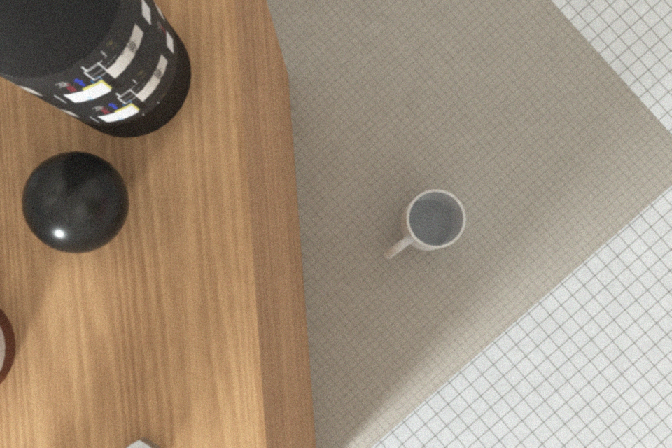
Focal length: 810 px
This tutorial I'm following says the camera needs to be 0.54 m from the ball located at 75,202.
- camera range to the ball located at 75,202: 0.422 m
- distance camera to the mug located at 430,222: 1.018 m
